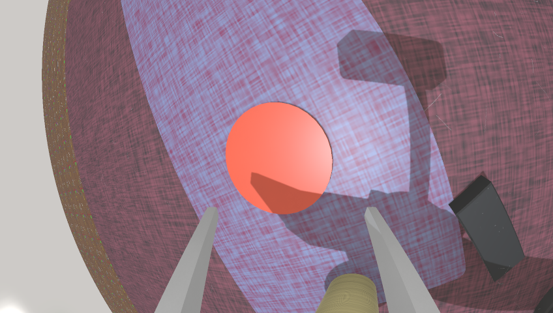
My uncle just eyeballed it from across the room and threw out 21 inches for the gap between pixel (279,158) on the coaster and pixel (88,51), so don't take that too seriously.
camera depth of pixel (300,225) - 7.5 inches
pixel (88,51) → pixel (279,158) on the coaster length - 15.2 inches
